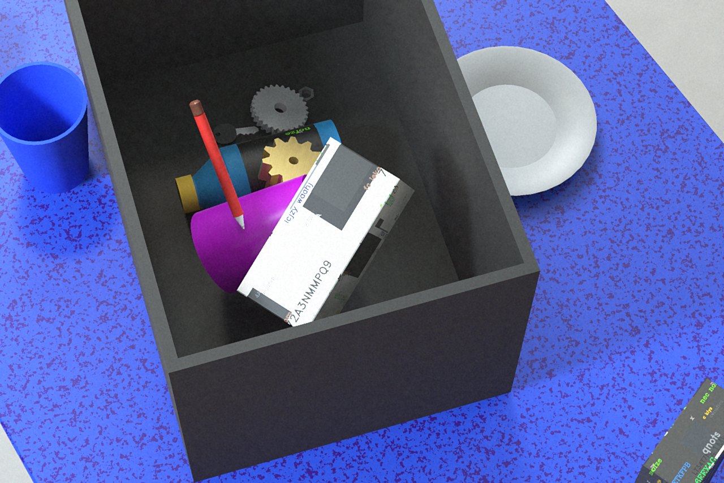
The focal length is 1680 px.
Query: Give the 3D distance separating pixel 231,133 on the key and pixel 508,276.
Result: I get 38.2 centimetres.
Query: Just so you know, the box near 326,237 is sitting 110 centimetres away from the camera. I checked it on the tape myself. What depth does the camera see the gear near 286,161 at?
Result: The depth is 122.2 centimetres.
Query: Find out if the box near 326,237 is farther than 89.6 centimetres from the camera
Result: yes
